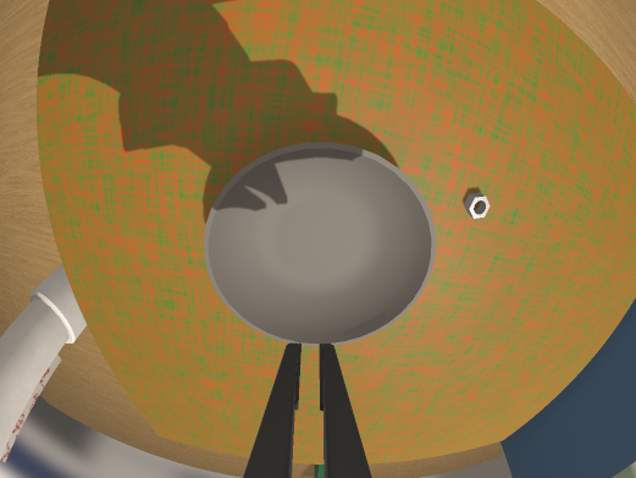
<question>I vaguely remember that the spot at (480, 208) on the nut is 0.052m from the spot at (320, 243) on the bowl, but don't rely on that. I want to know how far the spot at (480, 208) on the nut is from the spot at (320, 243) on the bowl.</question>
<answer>Somewhere around 0.12m.</answer>
